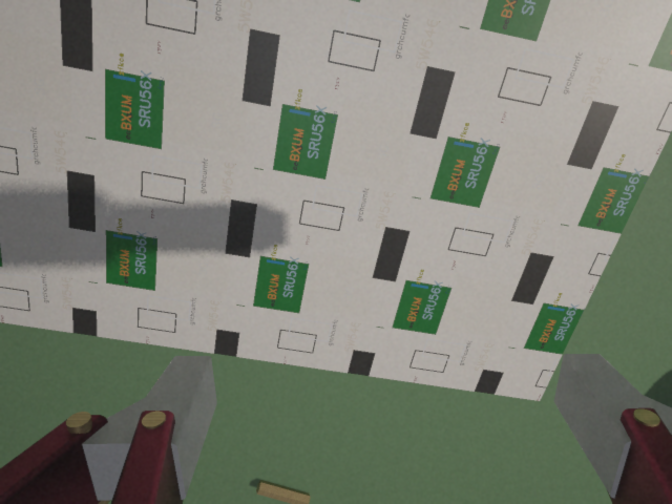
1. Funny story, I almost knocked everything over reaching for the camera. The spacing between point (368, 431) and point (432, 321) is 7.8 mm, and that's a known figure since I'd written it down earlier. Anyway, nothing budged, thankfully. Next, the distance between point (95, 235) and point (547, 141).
20cm
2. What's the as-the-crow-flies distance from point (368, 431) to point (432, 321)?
It looks closer to 7.8cm, so I'd double-check that 7.8 mm.
